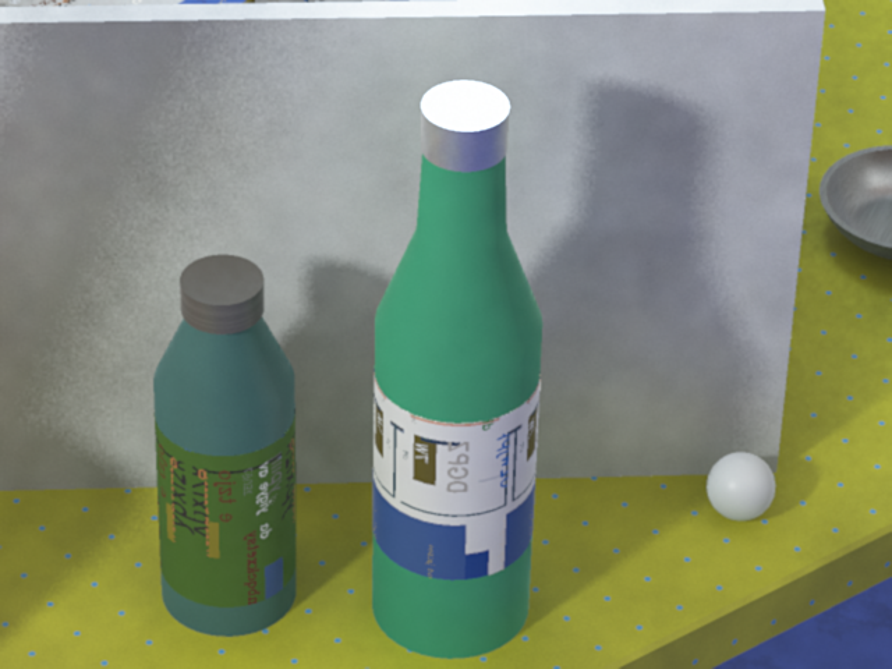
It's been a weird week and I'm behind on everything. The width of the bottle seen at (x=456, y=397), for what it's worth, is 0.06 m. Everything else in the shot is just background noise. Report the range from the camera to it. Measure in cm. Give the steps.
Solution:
True size: about 6.0 cm (from the question)
Opposite edges: (375, 368), (540, 372)
Size in the image = sqrt((540 - 375)^2 + (372 - 368)^2) = 165 px
Focal length: about 3470 px
Distance = focal length * true size / size in the image = 3470 * 6.0 / 165 = 126.2 cm
